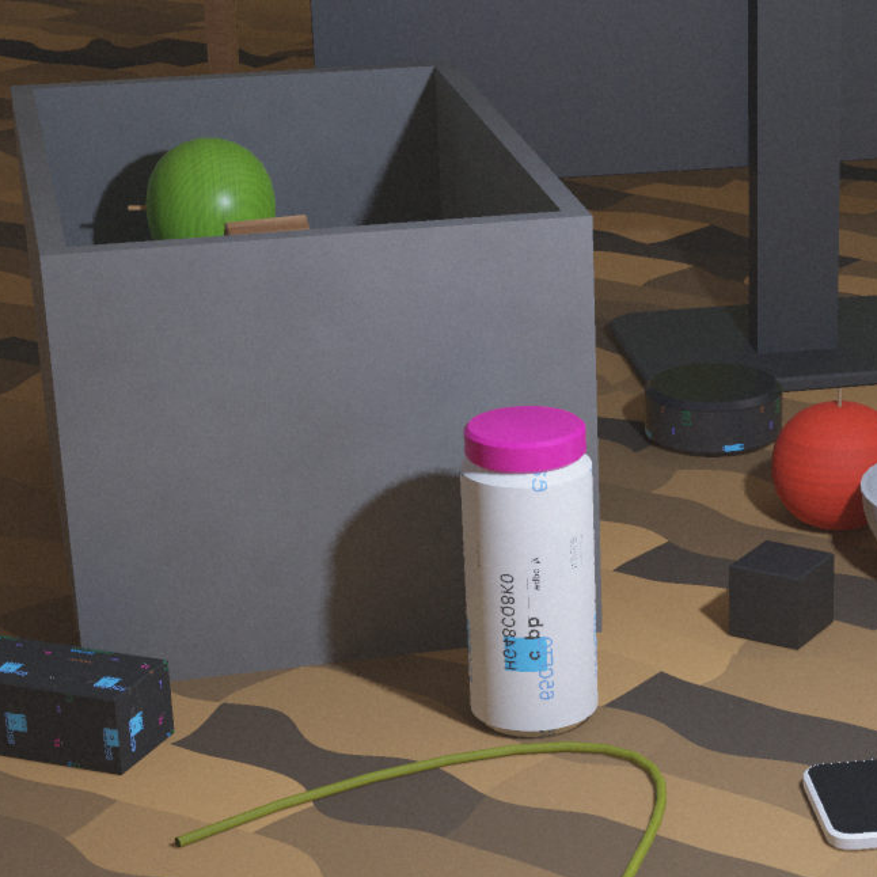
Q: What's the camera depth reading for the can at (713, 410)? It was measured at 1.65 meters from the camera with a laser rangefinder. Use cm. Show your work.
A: Depth = 165.0 cm, as given
No estimate is needed, so the answer is 165.0 cm.
